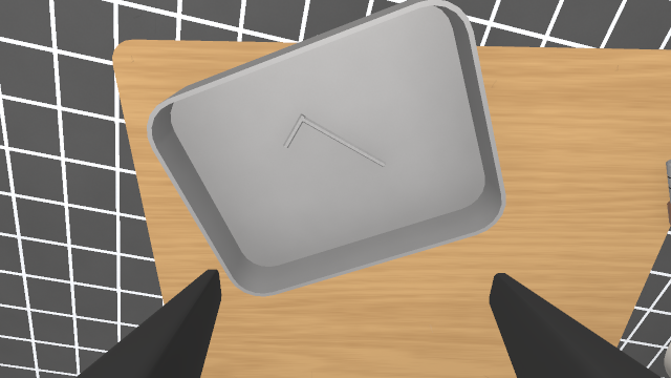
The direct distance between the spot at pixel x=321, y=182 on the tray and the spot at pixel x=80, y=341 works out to 8.5 inches.
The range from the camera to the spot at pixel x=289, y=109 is 8.5 inches.
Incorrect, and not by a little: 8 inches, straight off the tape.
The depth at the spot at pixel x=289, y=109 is 8 inches.
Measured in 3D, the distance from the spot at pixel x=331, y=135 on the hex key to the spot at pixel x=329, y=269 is 2.9 inches.
